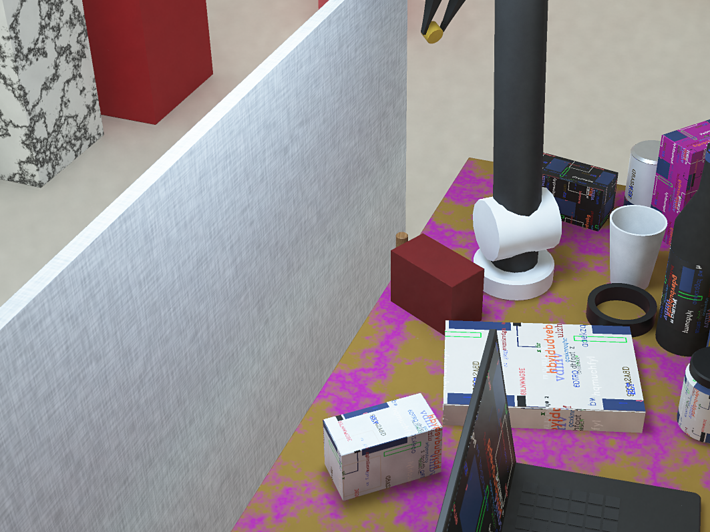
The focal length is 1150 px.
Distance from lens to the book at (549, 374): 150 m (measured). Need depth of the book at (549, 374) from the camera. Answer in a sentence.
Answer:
Roughly 145.9 centimeters. The 150 m figure must have the wrong number or unit.
